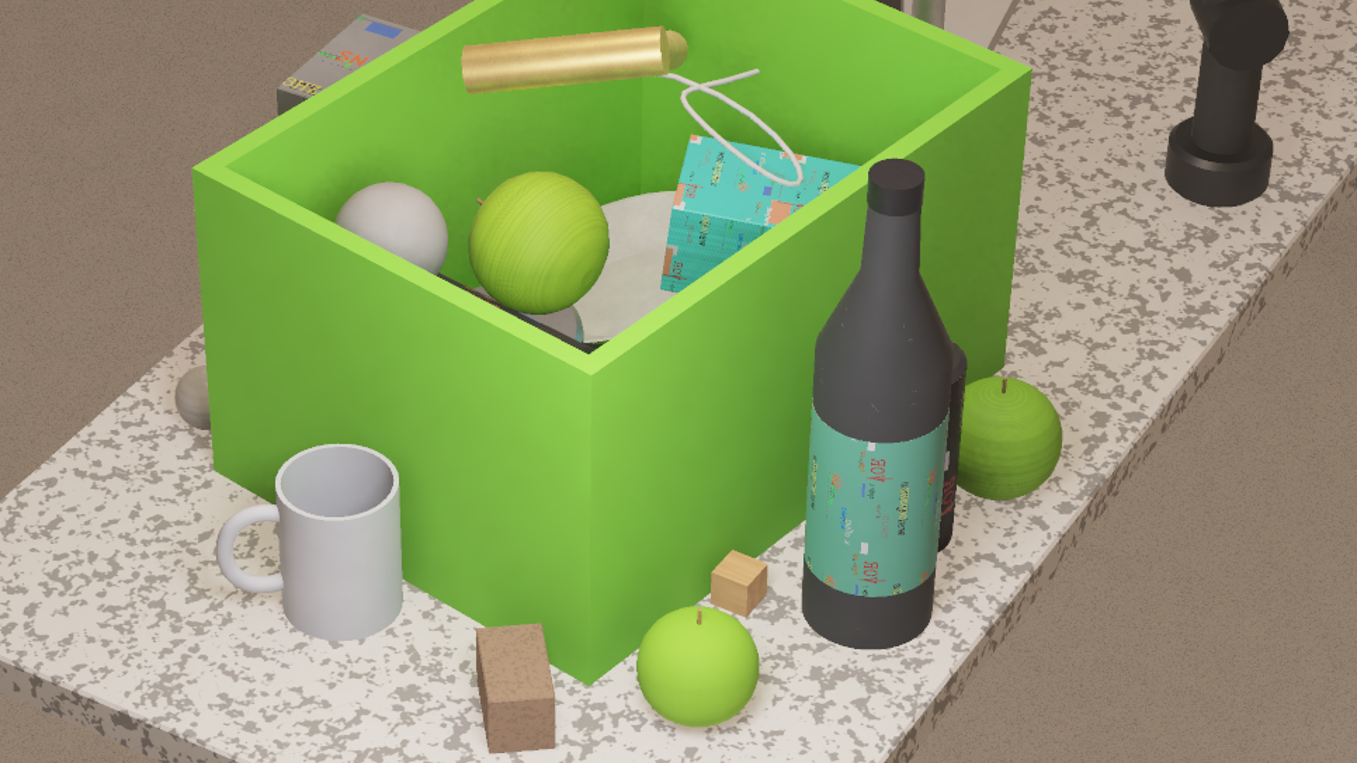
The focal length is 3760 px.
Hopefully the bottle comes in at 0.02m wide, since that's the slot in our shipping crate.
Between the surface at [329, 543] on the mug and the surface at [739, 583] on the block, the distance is 0.24m.
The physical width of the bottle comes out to 0.08m.
